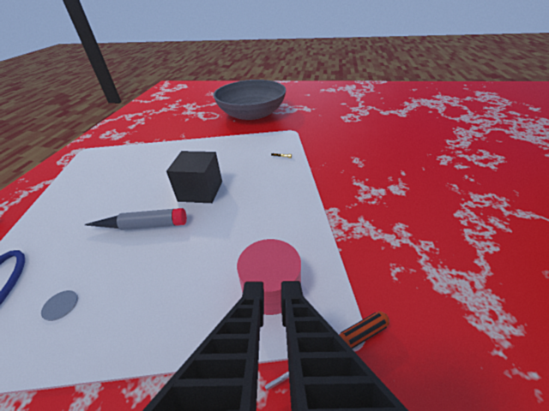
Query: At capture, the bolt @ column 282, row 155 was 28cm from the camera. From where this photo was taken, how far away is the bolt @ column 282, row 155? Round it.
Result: 28cm.
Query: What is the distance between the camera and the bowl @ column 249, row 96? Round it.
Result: 40cm.
